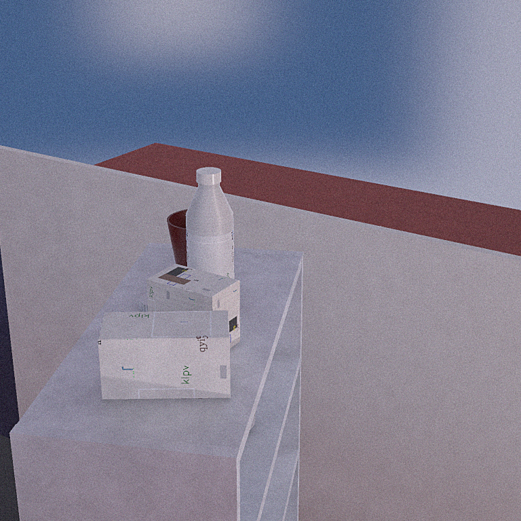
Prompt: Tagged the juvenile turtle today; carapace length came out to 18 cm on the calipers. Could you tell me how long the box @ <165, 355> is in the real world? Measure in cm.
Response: 13.6

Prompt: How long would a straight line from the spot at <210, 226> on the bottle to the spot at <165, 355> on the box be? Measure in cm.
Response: 21.3

